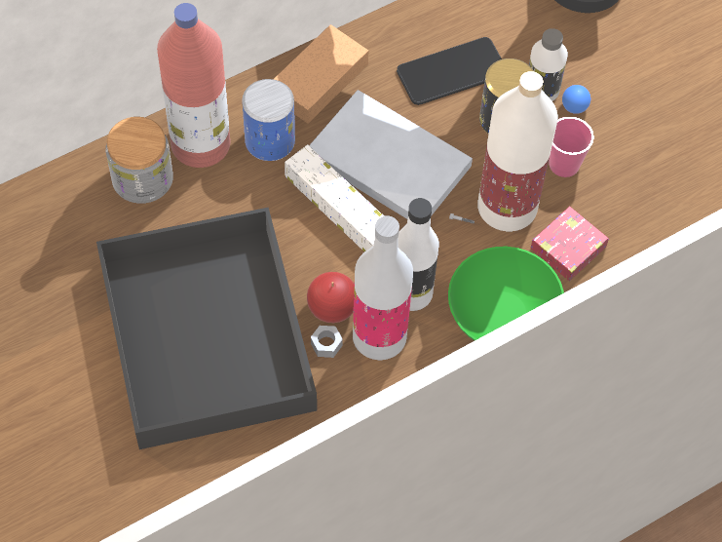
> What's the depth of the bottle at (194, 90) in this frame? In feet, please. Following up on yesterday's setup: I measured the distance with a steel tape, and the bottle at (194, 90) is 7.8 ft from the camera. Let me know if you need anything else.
7.8 ft.
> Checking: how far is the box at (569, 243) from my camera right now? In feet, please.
8.1 ft.
